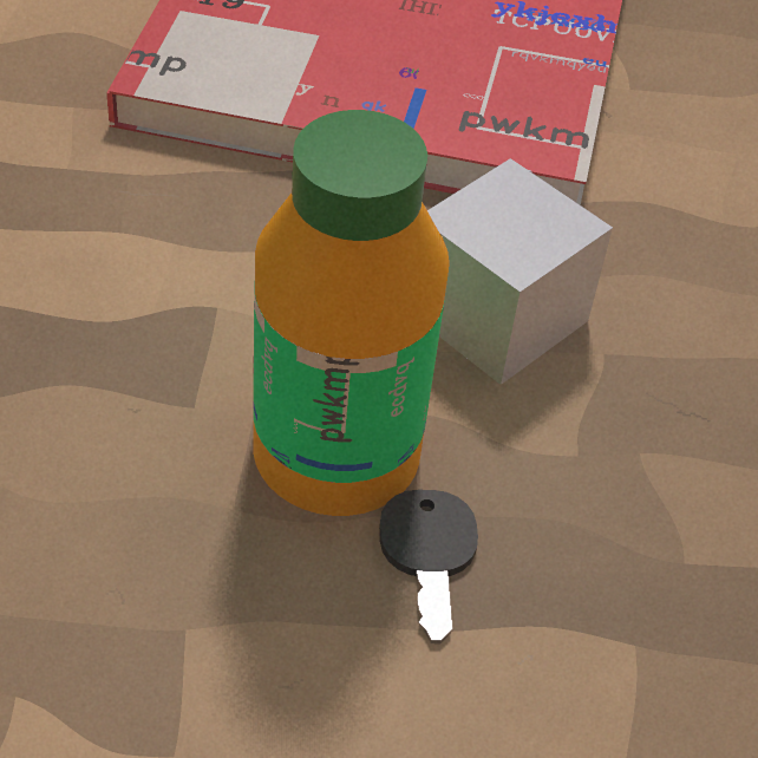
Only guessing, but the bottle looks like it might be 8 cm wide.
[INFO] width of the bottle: 4 cm
